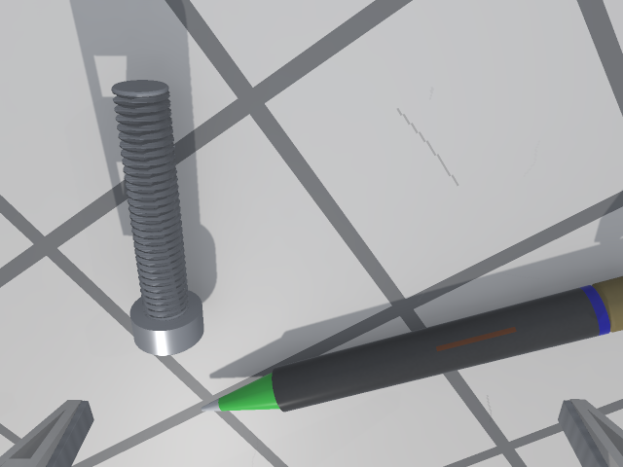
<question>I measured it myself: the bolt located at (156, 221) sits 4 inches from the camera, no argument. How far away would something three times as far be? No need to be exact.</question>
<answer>12 inches</answer>
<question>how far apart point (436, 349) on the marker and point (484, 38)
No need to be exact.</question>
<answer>3 inches</answer>
